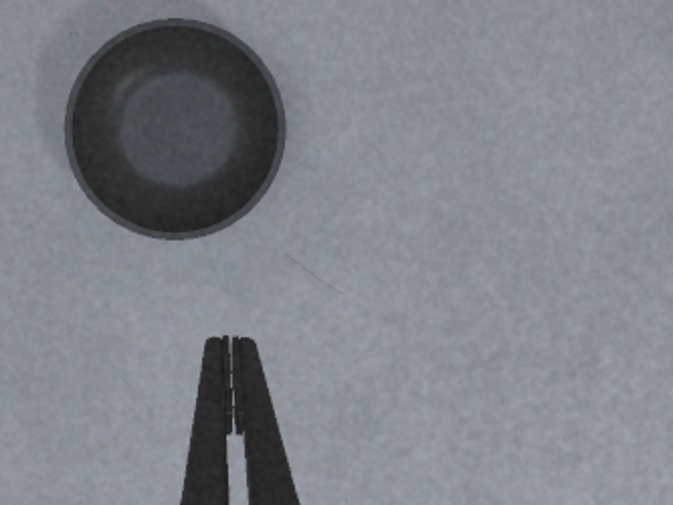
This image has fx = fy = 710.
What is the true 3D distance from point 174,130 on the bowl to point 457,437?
approx. 6.8 inches
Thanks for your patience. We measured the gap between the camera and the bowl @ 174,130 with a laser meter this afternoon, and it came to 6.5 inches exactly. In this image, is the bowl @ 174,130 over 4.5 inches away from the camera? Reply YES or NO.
YES
